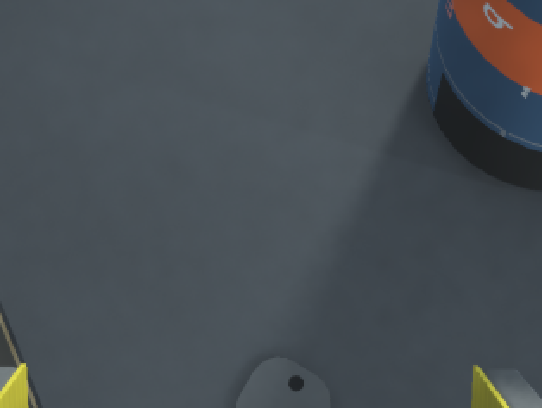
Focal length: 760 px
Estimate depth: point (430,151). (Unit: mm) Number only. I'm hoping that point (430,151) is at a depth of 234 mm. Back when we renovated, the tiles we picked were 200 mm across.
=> 216
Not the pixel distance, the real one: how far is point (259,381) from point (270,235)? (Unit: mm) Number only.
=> 40
